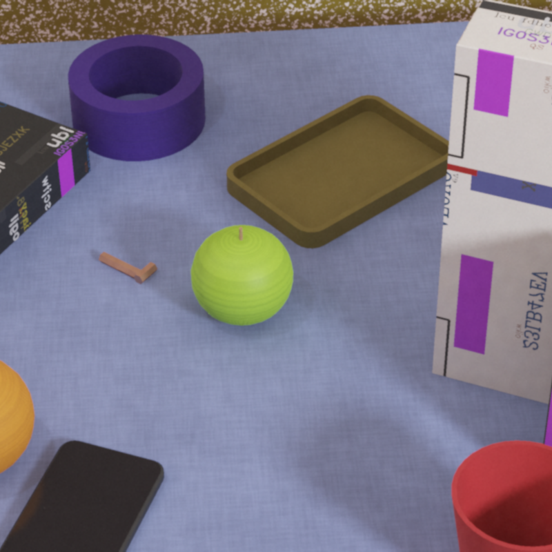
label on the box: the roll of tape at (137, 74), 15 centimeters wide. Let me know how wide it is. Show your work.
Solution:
Real span ≈ 15.0 cm (from the question)
There's nothing to calculate: the width is 15.0 cm.
